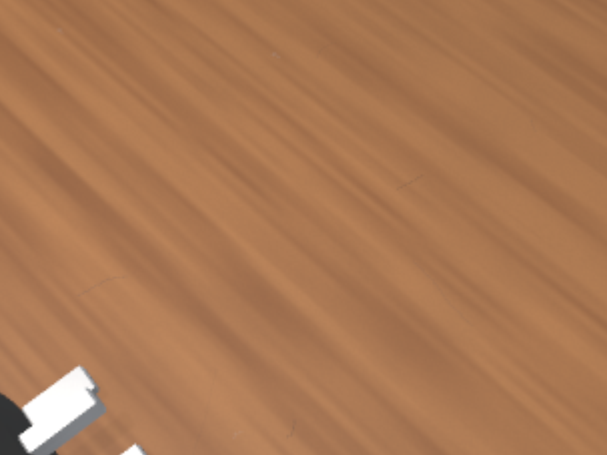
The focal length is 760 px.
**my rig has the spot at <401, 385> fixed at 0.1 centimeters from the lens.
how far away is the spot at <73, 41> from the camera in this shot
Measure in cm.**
Maybe 21.3 centimeters.

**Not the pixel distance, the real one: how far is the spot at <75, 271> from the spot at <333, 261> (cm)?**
Around 6.3 centimeters, point to point.

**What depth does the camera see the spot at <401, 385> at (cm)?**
Roughly 17 centimeters. The 0.1 centimeters figure must have the wrong number or unit.

